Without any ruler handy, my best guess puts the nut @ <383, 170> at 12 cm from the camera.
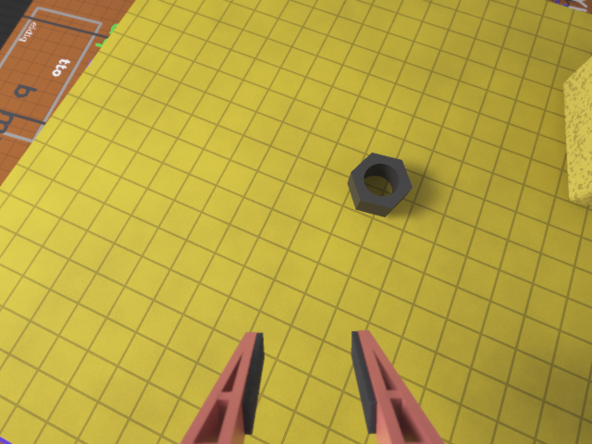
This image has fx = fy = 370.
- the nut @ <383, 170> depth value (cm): 18.6
